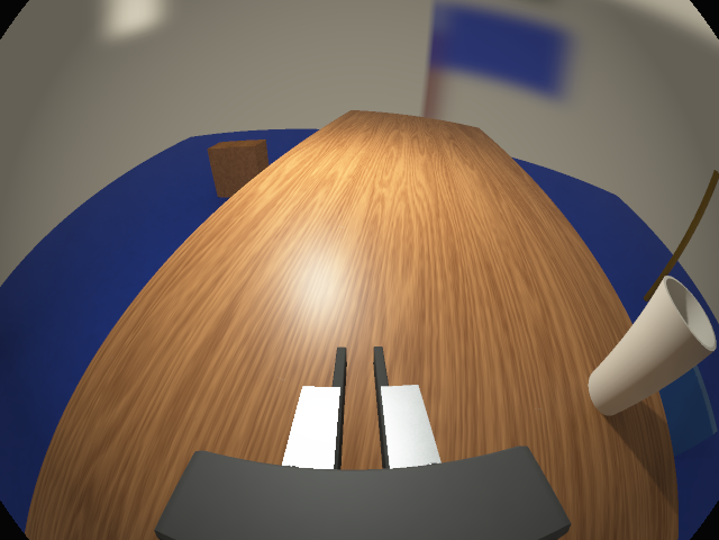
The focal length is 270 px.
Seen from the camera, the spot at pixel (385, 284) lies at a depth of 23.7 cm.
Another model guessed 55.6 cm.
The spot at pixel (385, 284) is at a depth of 23.7 cm.
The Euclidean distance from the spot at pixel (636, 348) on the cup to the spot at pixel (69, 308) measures 243.3 cm.
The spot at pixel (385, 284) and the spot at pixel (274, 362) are 11.7 cm apart.
